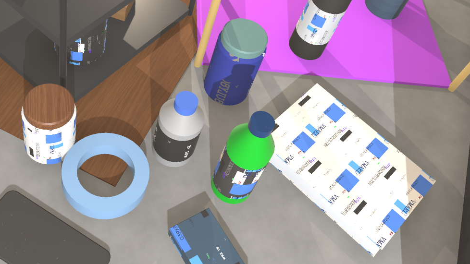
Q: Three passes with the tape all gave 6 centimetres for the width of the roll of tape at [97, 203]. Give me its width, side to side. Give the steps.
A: Actual span ~ 6.0 cm (from the question)
So the width is 6.0 cm.
